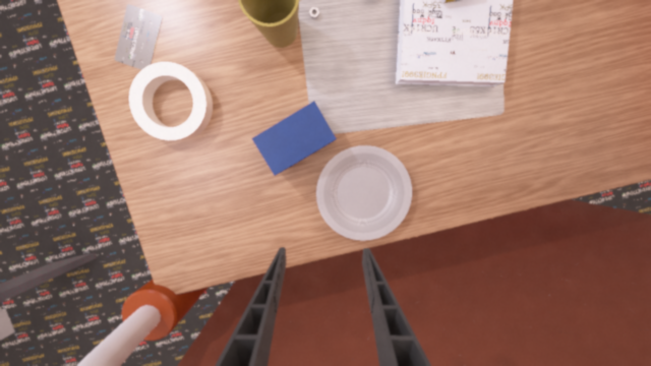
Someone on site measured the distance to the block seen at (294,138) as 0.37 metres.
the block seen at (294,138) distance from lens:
0.37 metres
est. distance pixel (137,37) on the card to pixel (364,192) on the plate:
0.43 metres
